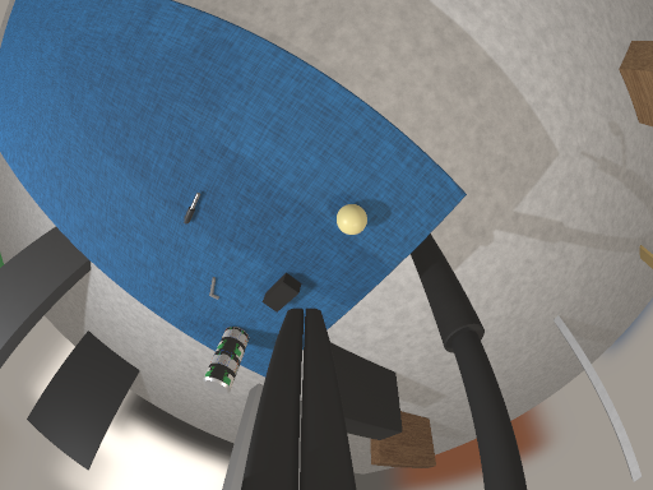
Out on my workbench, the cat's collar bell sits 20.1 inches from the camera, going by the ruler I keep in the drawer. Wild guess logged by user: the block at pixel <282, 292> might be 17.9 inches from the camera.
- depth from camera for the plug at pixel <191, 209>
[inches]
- The camera sees the plug at pixel <191, 209> at a depth of 13.6 inches.
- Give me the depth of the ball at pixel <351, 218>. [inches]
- Relative to the camera, the ball at pixel <351, 218> sits at a depth of 12 inches.
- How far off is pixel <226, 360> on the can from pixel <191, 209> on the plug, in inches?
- Pixel <191, 209> on the plug and pixel <226, 360> on the can are 10.5 inches apart.
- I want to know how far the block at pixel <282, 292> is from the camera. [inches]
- Relative to the camera, the block at pixel <282, 292> sits at a depth of 15.2 inches.
